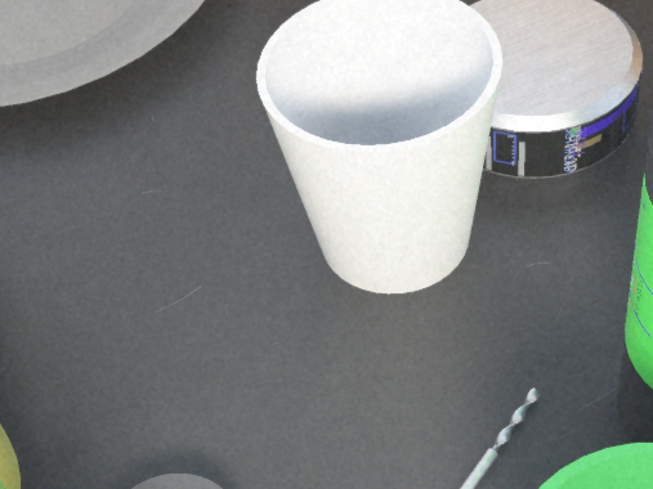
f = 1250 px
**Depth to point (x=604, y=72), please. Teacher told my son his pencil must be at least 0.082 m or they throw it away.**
0.499 m.

